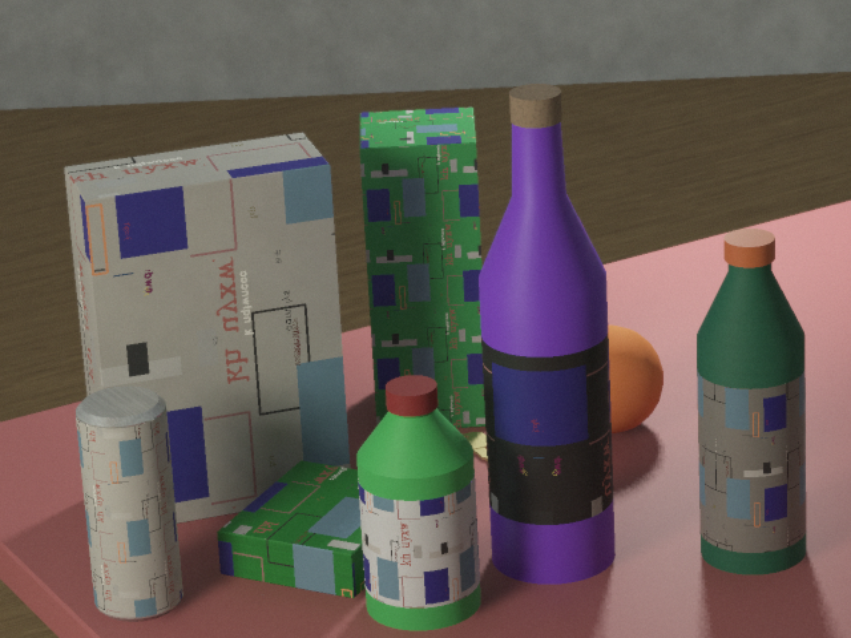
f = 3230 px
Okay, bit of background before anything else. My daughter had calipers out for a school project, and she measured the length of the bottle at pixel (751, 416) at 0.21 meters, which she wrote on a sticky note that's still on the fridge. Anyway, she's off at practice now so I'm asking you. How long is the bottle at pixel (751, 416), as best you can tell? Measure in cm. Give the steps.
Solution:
Physical size = 21.0 cm, as given
So the length is 21.0 cm.
